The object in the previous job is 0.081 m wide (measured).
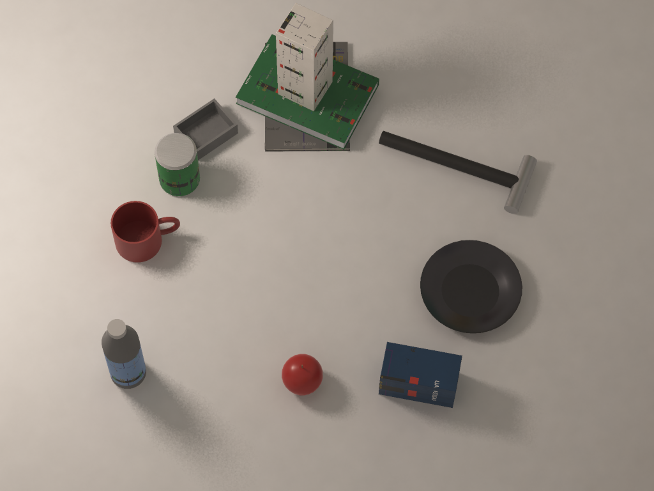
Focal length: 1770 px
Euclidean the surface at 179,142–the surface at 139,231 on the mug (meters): 0.2
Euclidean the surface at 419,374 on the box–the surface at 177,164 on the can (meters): 0.6
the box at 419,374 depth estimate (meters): 3
